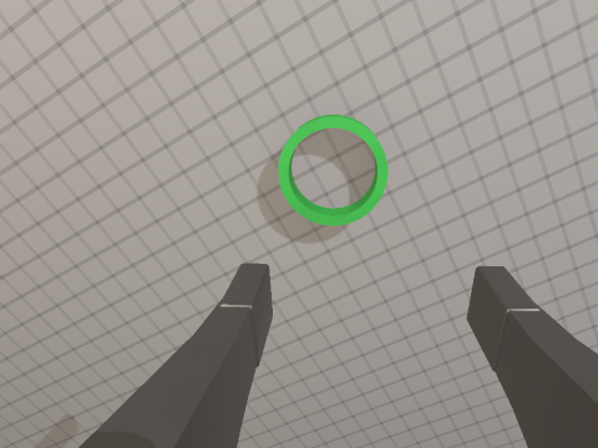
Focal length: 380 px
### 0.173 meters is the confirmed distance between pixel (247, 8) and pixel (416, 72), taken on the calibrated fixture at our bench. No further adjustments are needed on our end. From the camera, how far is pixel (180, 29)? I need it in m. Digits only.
0.387

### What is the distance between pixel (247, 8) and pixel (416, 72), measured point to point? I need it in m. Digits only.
0.173

